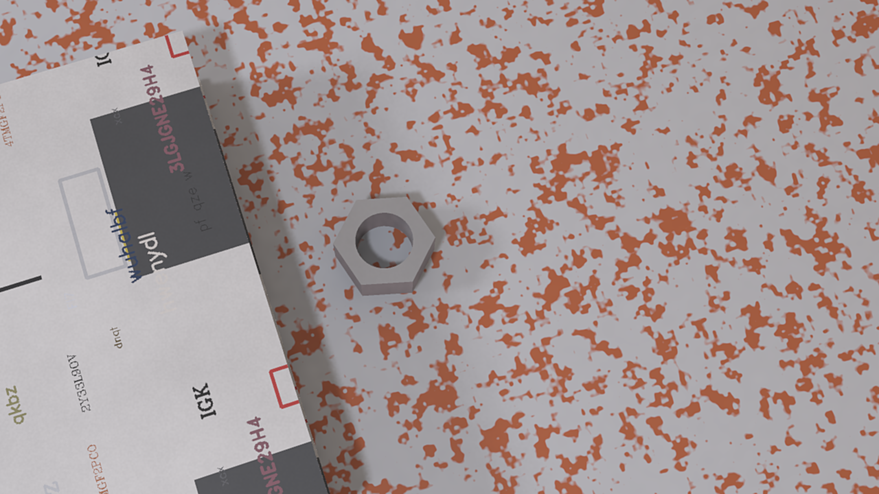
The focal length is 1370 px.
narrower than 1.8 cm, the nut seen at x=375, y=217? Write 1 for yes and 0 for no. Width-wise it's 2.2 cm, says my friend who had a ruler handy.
0

